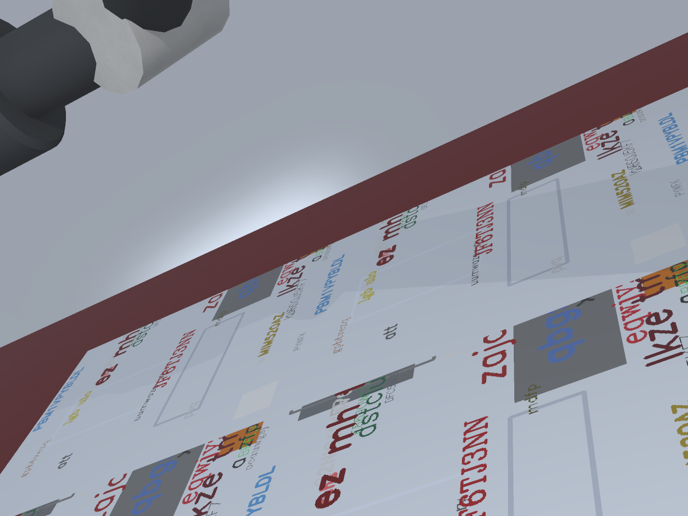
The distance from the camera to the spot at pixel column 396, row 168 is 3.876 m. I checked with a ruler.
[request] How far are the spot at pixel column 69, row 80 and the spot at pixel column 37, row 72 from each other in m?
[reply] 0.012 m.
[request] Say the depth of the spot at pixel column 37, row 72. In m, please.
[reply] 0.367 m.
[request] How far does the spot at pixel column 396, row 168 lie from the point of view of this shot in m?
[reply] 3.876 m.
